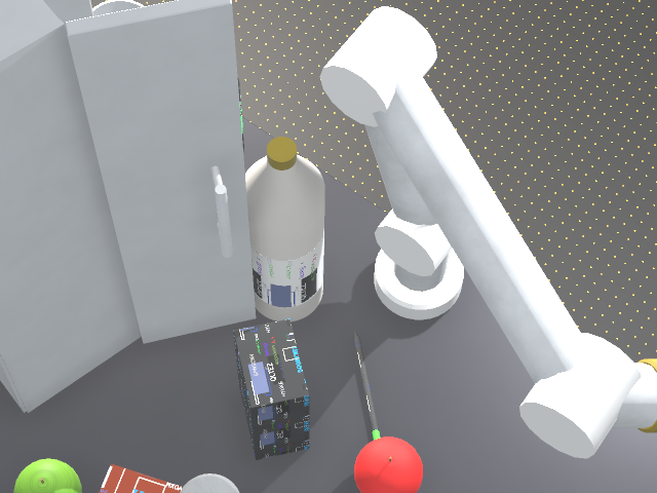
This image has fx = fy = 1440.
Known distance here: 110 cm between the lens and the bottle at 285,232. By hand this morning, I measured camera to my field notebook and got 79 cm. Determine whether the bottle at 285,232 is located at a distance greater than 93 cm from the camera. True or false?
true
